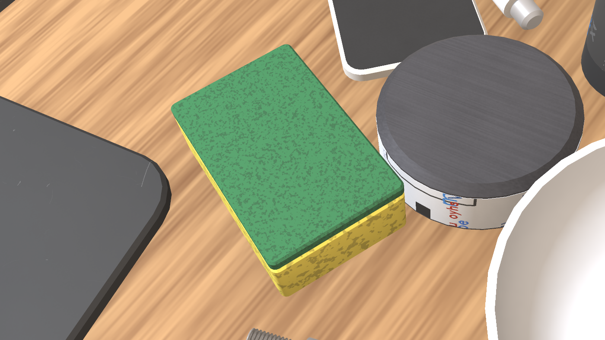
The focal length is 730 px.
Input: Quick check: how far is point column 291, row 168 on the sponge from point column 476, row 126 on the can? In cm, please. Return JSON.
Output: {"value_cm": 7.7}
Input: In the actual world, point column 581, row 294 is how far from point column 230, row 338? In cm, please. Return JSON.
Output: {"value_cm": 14}
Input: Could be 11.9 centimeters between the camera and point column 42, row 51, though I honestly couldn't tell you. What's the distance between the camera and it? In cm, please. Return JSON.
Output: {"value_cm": 40.9}
